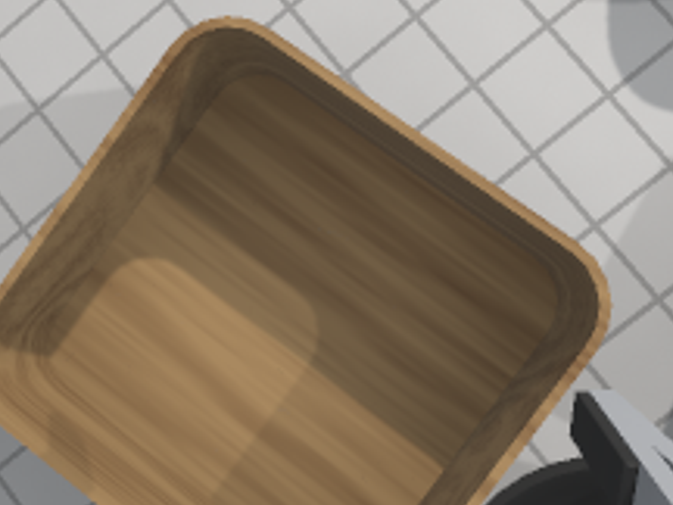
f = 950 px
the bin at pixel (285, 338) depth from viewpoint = 25.3 cm.
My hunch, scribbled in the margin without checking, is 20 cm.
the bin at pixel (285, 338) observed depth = 25.3 cm.
